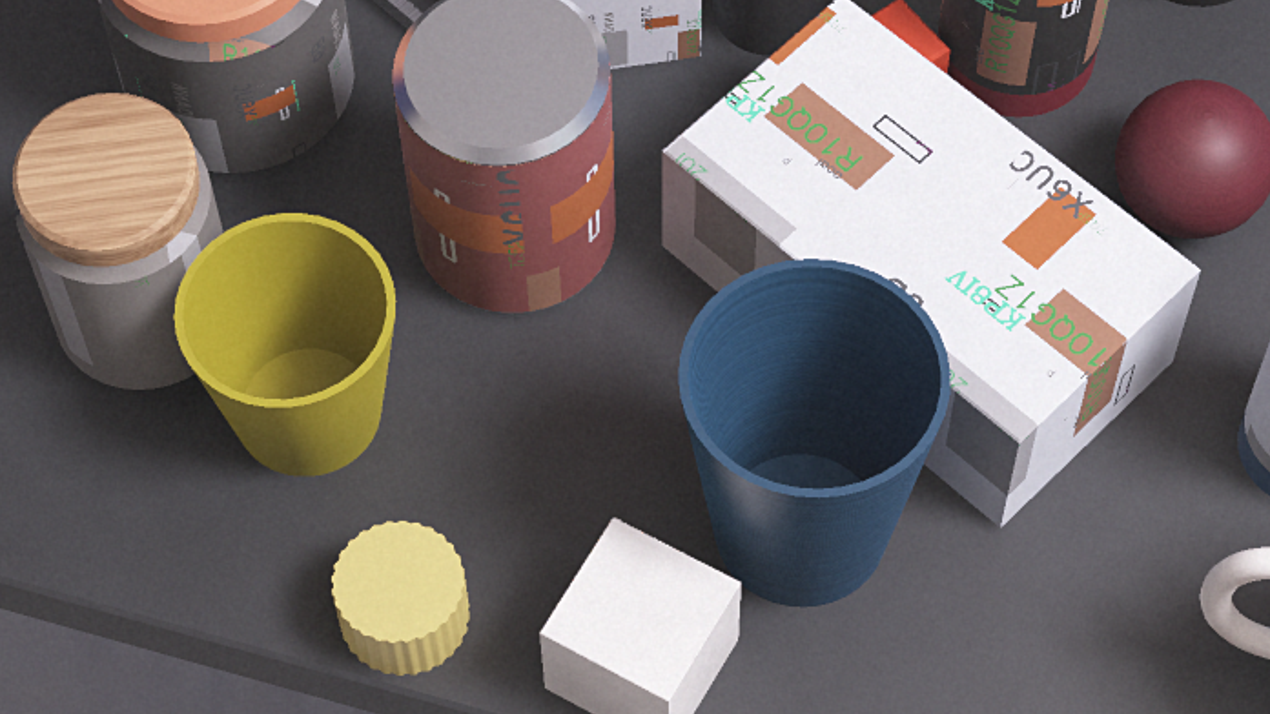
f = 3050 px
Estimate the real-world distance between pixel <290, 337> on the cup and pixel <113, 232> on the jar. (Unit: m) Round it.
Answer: 0.1 metres
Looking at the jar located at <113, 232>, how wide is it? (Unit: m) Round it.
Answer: 0.07 metres
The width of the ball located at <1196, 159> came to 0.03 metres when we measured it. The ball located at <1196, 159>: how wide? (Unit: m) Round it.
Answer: 0.03 metres
